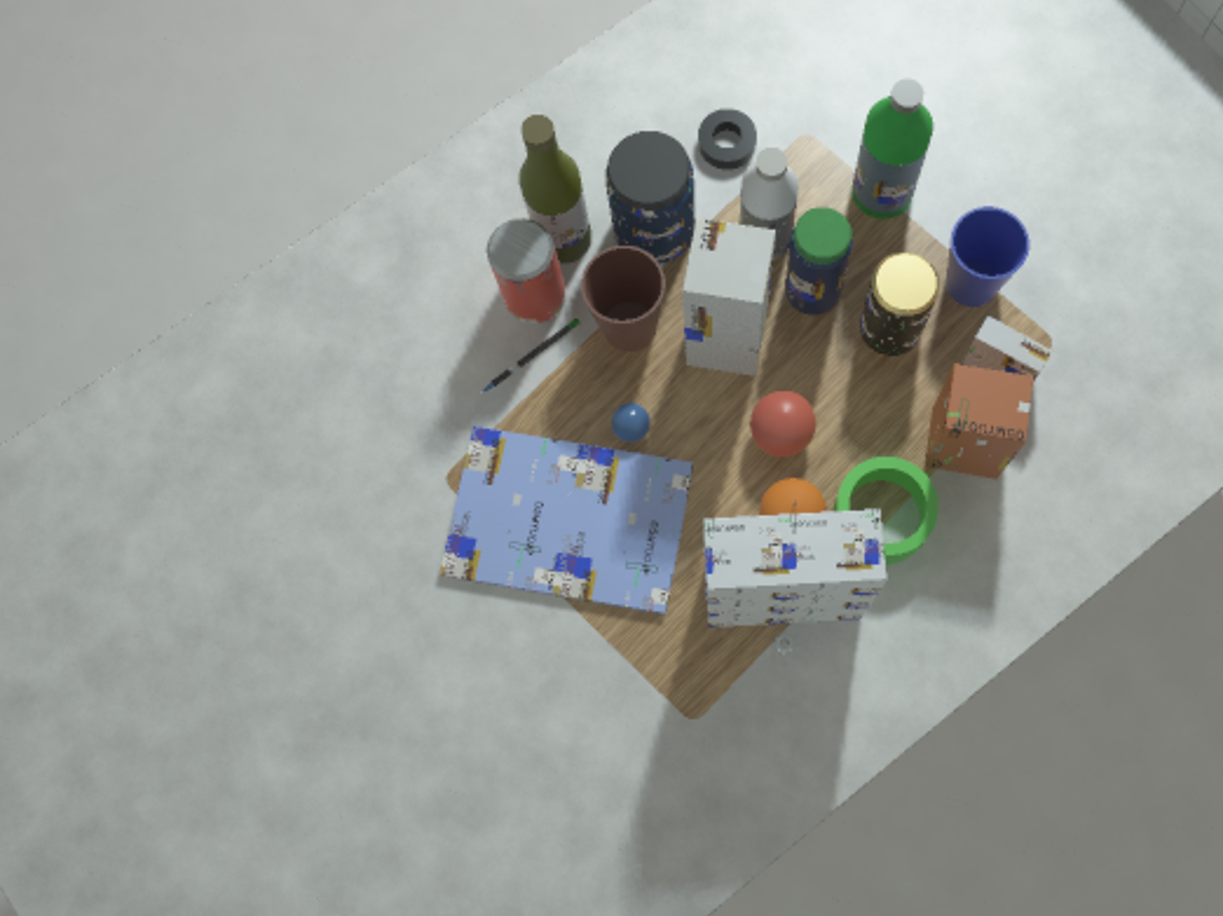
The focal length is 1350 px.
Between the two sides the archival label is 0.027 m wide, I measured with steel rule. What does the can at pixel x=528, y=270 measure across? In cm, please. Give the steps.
Distance from the camera ~ 131.6 cm
Opposite edges: (498, 280), (556, 261)
Apparent span = sqrt((556 - 498)**2 + (280 - 261)**2) = 61 px
True span = distance from the camera * apparent span / focal length = 131.6 * 61 / 1350 = 5.9 cm
